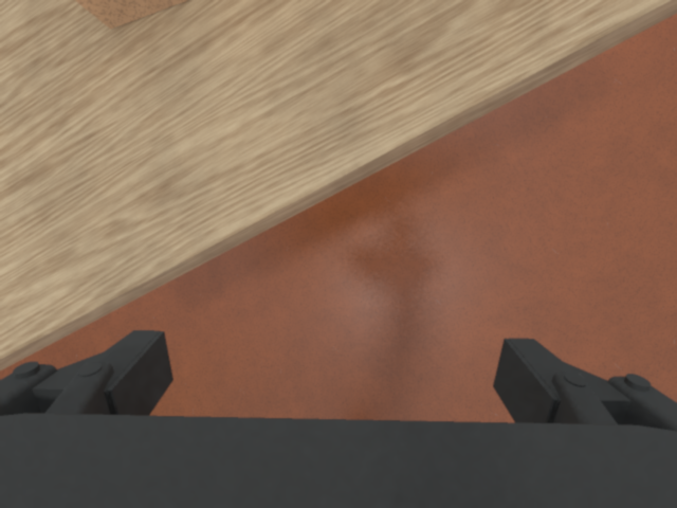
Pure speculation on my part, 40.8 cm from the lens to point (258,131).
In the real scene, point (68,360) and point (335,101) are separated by 122.2 cm, point to point.
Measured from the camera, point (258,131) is 18.4 cm away.
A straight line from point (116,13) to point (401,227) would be 69.4 cm long.
